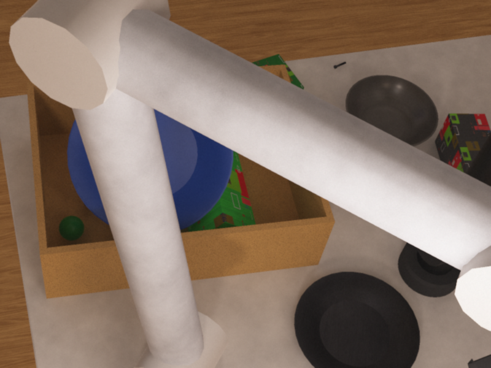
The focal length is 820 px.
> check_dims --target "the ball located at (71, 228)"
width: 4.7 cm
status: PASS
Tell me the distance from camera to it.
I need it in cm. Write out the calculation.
Actual size = 4.7 cm, as given
Edge pixels: (59, 228), (83, 228)
Size in pixels = 83 - 59 = 24 px
Depth = focal length · actual size / size in pixels = 820 · 4.7 / 24 = 160.6 cm
